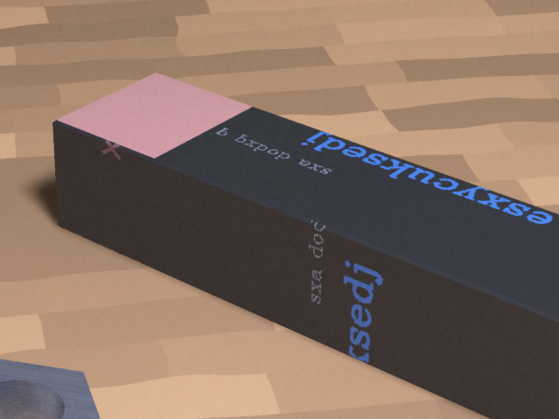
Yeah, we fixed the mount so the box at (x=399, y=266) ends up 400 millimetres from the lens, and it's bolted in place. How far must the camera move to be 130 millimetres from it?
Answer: It works out to 270 millimetres.
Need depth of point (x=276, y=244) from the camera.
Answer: It's 424 millimetres away.
